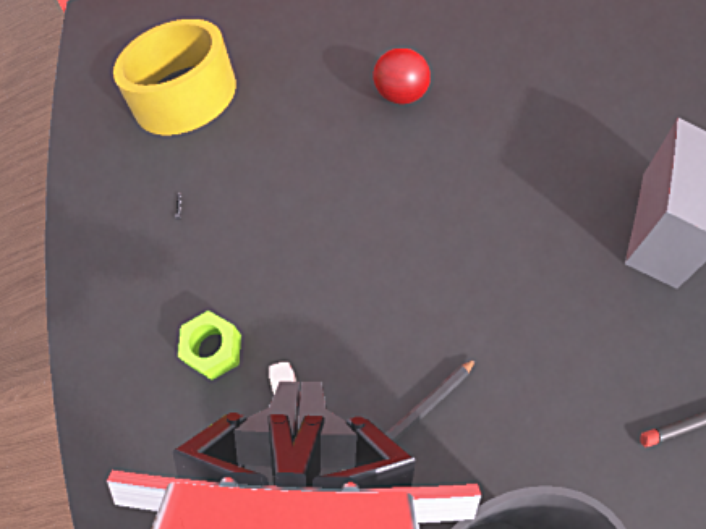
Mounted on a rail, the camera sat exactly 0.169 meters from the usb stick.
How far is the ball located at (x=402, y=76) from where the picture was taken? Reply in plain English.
The distance between the lens and the ball located at (x=402, y=76) is 0.337 meters.
